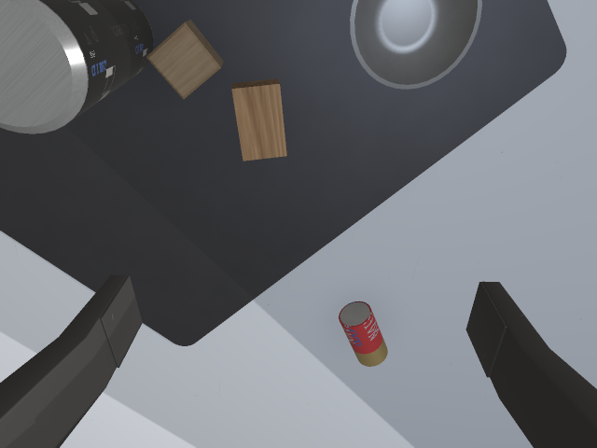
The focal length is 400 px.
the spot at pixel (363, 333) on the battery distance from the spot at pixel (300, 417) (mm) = 177
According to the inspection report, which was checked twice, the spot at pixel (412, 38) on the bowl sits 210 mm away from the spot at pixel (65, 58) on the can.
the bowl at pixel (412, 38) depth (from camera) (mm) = 264
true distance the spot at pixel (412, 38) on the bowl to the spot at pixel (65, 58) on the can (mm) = 210
